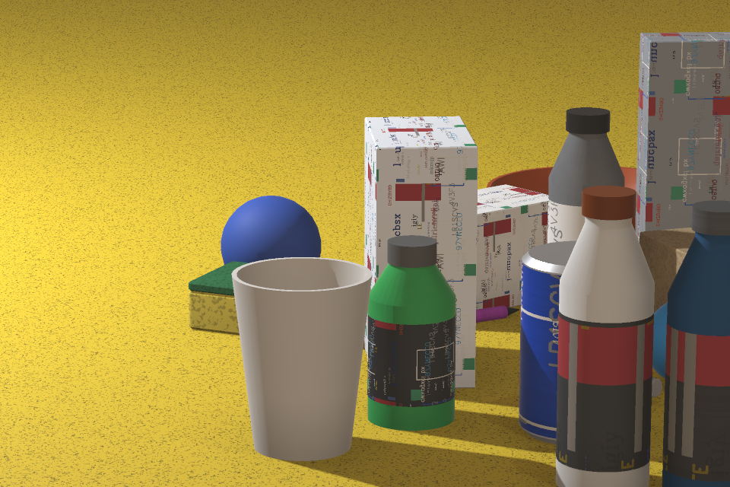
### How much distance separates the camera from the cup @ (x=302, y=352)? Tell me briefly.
Close to 1.55 m.

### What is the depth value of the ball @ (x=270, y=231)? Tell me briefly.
Somewhere near 1.9 m.

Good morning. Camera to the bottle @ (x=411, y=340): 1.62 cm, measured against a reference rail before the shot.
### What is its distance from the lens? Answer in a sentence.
It looks closer to 1.62 m, so I'd double-check that 1.62 cm.

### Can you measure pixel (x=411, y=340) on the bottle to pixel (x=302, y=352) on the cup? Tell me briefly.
Around 0.09 m.

